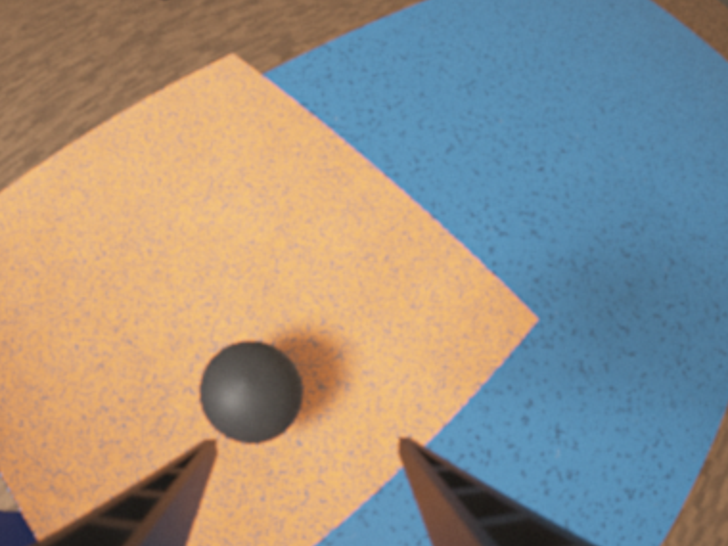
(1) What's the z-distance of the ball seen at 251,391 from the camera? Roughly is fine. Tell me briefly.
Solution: I'd estimate 21 cm.
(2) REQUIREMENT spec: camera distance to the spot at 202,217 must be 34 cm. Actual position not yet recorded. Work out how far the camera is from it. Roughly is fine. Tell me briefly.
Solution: 32 cm, roughly.
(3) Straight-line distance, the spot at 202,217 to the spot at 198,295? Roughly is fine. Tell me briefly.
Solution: 6 cm or so.
